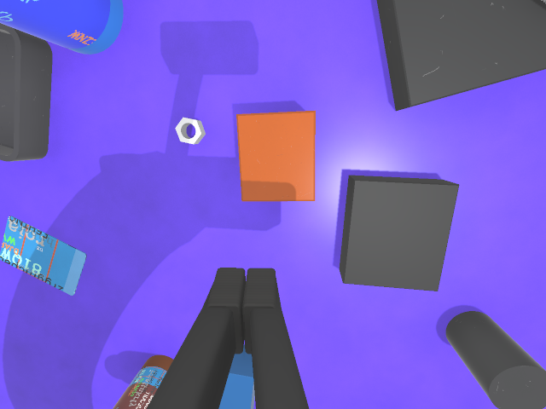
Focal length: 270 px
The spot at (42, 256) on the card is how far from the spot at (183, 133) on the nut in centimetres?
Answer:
20.1 cm.
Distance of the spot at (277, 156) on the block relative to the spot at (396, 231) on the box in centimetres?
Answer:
10.8 cm.
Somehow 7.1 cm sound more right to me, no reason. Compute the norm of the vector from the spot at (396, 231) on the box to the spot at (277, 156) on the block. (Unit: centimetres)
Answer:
10.8 cm.
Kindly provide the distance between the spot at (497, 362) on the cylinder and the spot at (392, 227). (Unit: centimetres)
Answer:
11.7 cm.
